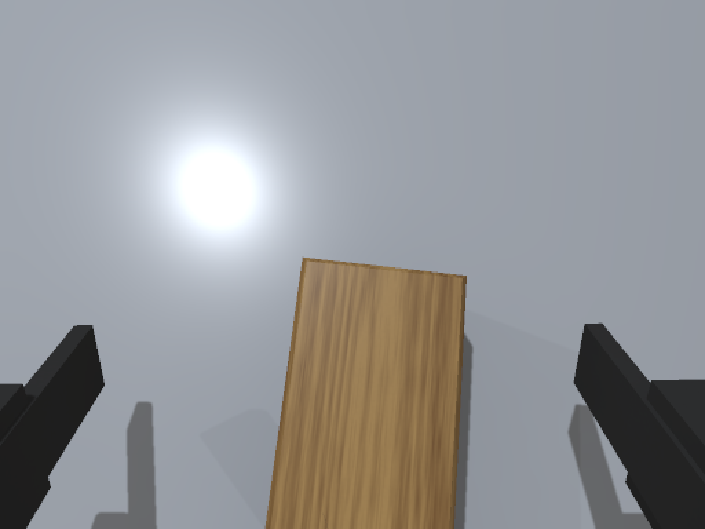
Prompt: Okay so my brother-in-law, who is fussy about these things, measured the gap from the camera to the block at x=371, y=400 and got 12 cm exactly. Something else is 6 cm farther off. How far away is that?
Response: 18 cm

